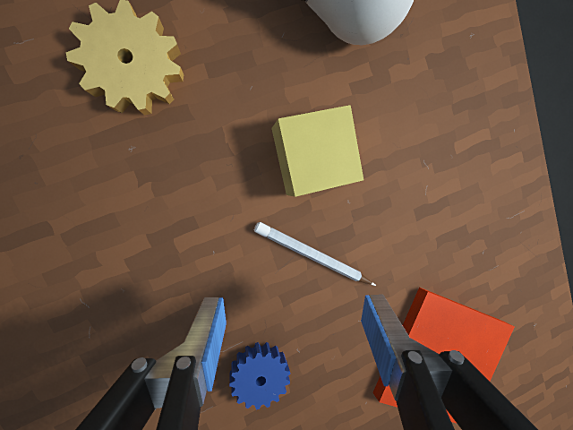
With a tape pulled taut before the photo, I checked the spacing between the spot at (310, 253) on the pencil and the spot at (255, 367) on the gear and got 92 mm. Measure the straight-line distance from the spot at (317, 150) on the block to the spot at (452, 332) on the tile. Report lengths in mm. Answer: About 196 mm
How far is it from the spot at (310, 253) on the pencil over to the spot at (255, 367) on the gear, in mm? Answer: 92 mm
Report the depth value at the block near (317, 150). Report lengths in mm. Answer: About 172 mm
